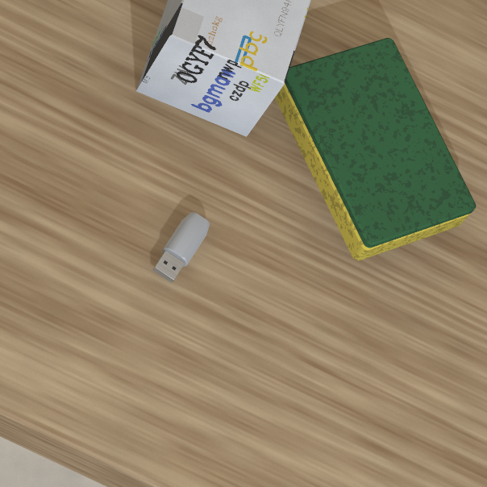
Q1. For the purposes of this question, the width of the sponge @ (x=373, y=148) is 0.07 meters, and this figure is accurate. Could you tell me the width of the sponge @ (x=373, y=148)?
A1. 0.07 meters

